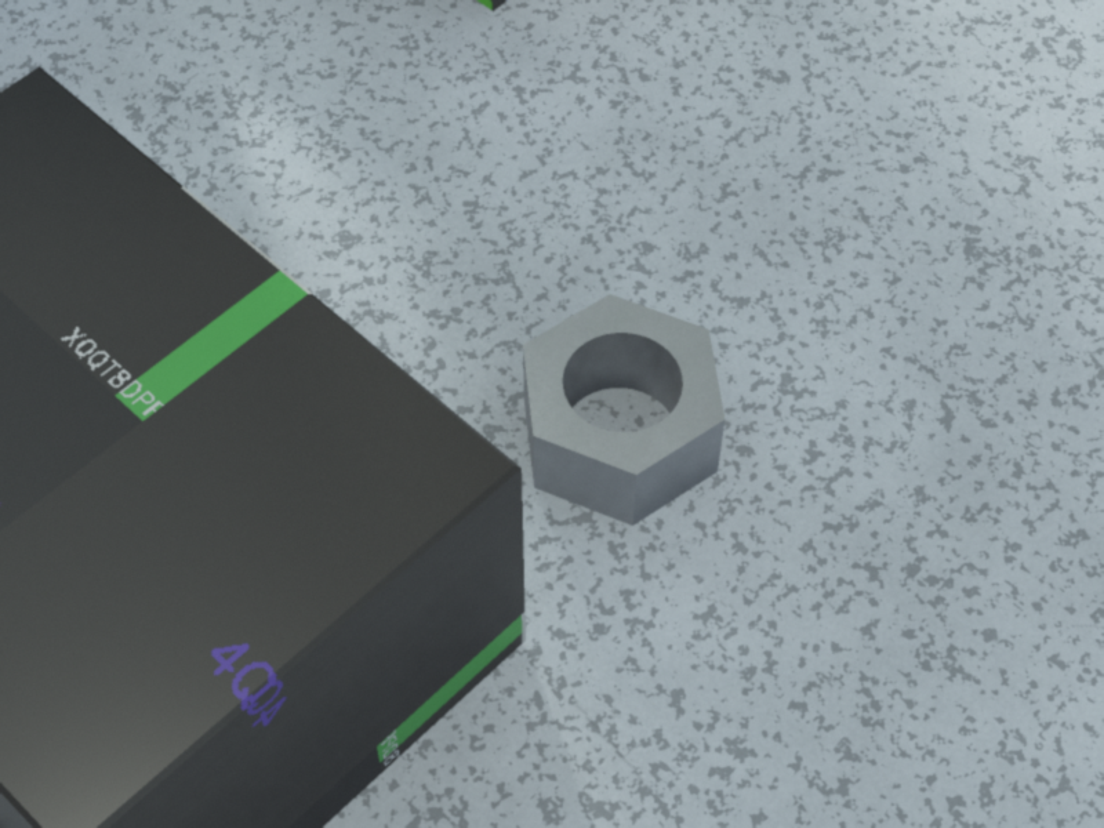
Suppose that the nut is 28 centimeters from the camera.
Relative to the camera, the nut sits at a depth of 28 centimeters.
